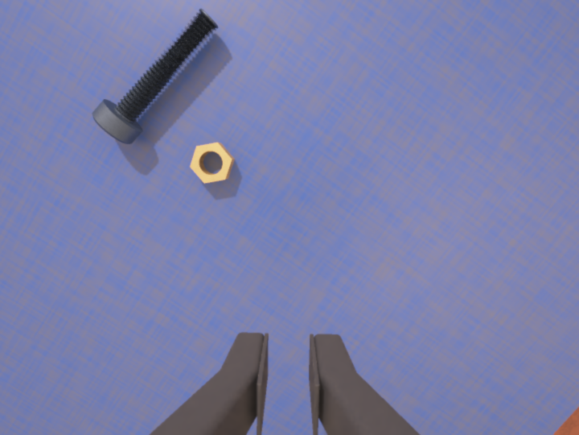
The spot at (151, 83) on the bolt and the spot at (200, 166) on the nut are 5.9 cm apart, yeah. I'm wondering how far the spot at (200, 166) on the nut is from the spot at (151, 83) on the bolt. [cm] That's given as 5.9 cm.
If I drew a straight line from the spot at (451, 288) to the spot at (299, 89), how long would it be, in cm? Straight line: 18 cm.
